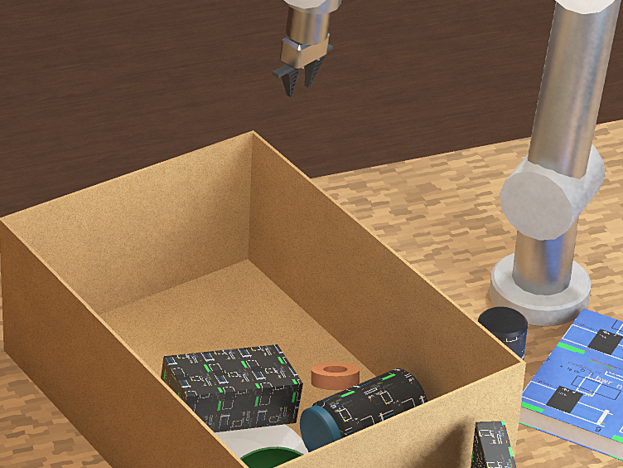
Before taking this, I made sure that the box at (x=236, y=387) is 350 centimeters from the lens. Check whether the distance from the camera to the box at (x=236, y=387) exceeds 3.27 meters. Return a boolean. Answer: true
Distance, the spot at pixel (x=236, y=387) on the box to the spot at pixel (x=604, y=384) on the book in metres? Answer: 0.56
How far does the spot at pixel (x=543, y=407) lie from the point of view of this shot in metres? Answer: 3.6
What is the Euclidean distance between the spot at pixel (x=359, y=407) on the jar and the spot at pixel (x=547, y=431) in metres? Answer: 0.31
